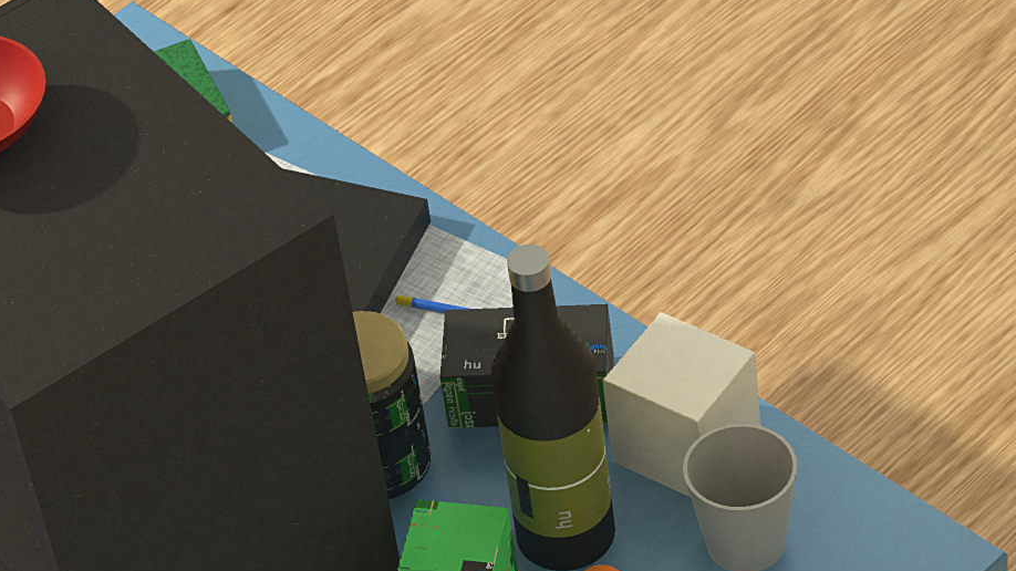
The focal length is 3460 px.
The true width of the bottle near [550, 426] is 0.07 metres.
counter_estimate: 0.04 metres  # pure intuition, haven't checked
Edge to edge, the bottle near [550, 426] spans 0.07 metres.
